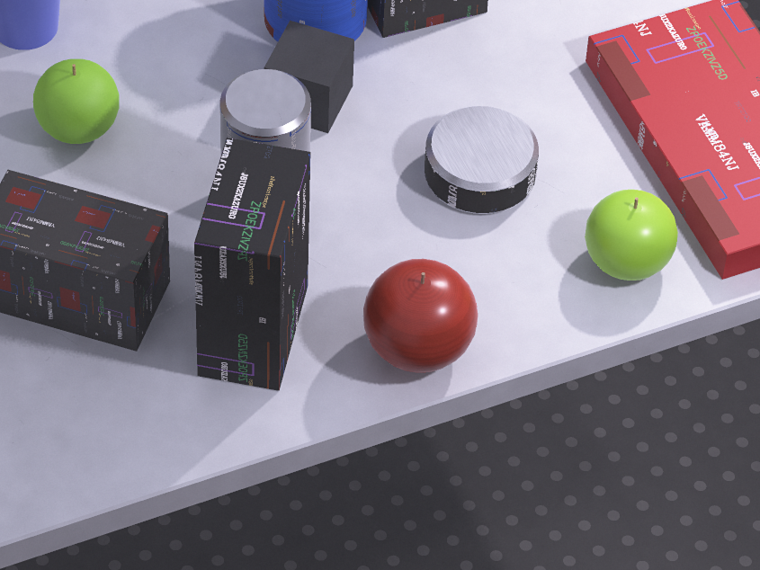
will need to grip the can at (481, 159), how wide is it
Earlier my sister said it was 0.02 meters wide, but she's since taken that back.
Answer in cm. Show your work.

Distance: about 225.6 cm
Edges: (424, 160), (537, 160)
Size in the image = 537 - 424 = 113 px
Focal length: about 3010 px
Actual size = distance * size in the image / focal length = 225.6 * 113 / 3010 = 8.5 cm
